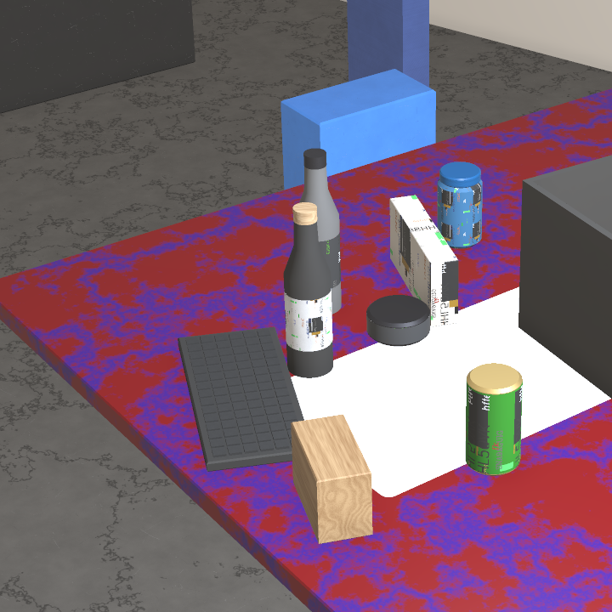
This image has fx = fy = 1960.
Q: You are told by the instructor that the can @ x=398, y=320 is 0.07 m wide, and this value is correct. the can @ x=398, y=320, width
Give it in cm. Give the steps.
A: Actual span = 7.0 cm (your figure)
Answer: 7.0 cm
